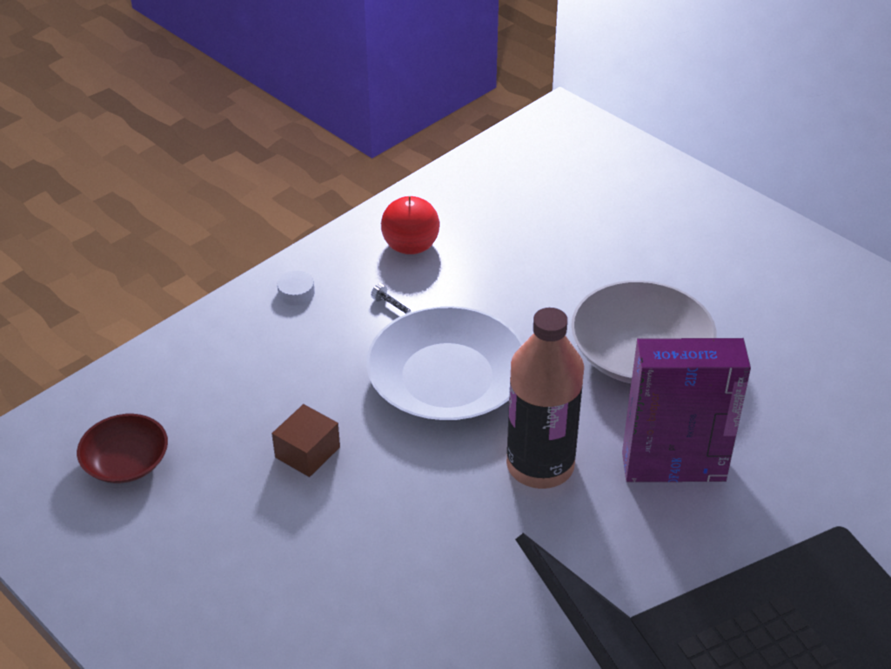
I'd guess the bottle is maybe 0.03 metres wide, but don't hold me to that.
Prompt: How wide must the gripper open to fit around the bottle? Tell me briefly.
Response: Probably around 0.06 metres.

